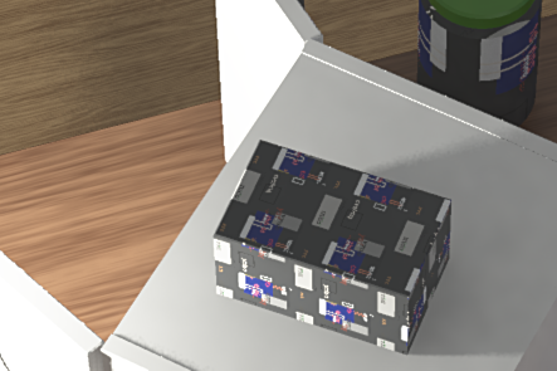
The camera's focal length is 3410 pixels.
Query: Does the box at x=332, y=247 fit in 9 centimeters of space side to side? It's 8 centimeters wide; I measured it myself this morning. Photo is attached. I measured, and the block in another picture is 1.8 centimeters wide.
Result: yes
